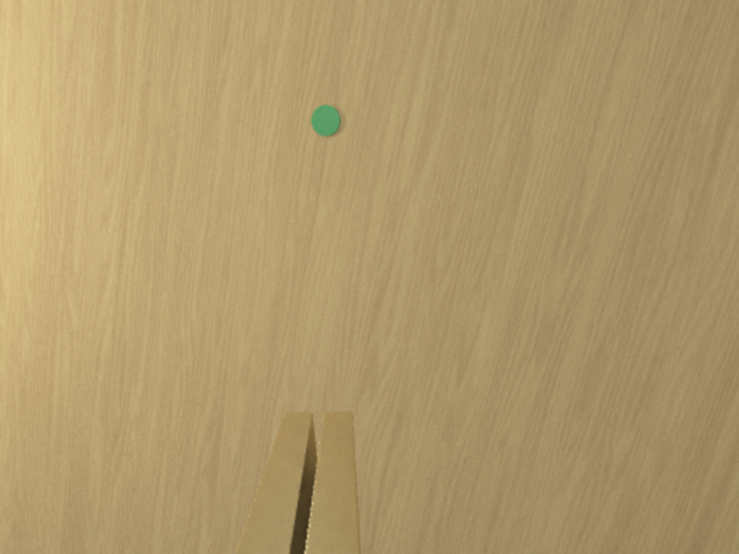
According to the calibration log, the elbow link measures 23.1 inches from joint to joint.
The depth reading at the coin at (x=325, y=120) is 13.8 inches.
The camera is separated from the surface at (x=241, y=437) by 16.3 inches.
